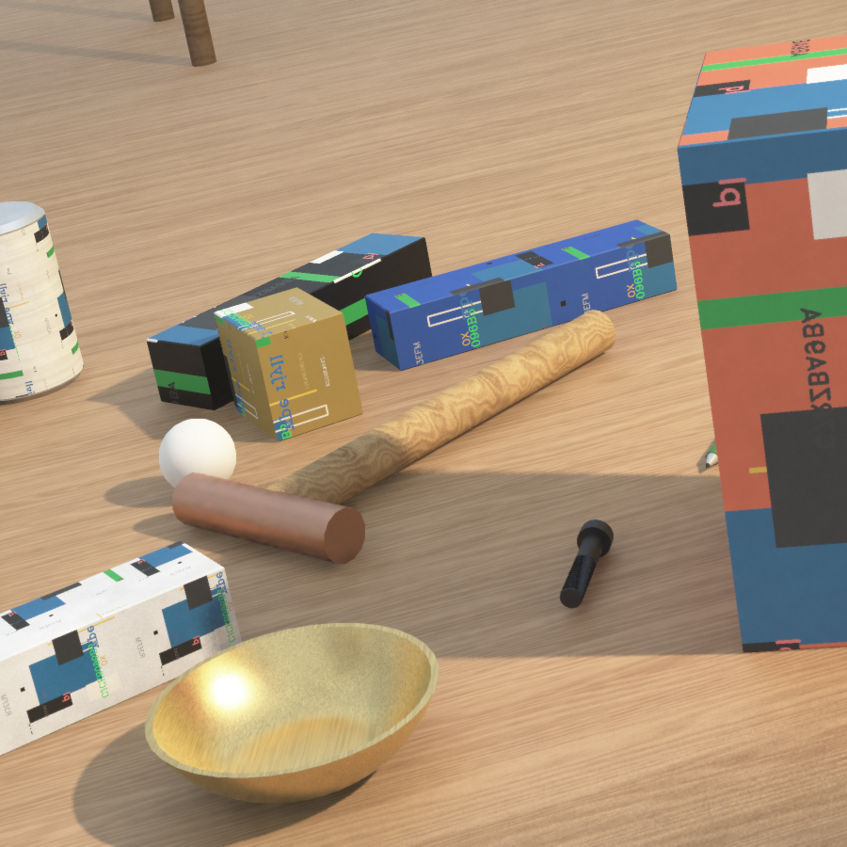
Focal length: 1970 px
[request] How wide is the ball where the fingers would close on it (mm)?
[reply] 38 mm.
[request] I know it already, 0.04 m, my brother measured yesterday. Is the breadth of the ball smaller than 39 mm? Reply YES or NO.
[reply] NO.
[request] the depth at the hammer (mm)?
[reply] 1039 mm.
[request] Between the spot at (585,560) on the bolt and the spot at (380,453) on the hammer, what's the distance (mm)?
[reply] 181 mm.
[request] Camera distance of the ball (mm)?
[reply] 1052 mm.
